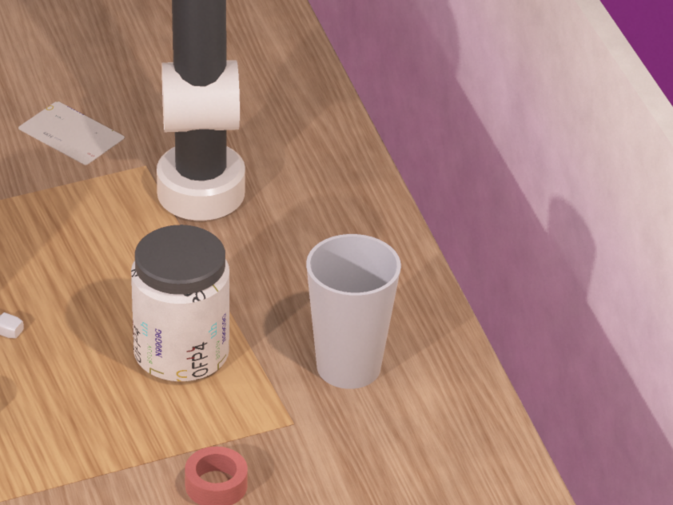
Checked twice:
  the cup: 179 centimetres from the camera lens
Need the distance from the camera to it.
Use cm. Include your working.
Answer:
Distance from the camera ≈ 179.0 cm, as given
So the depth is 179.0 cm.
